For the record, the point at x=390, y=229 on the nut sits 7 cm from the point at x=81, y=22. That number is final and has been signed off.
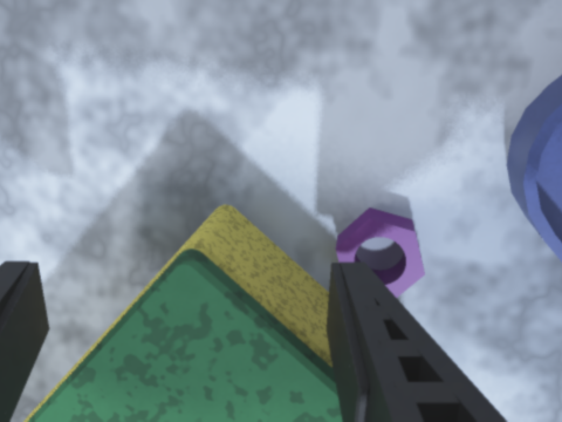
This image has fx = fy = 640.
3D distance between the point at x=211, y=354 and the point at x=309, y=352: 1.6 cm
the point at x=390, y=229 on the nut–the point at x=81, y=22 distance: 7 cm
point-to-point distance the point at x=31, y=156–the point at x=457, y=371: 9.6 cm
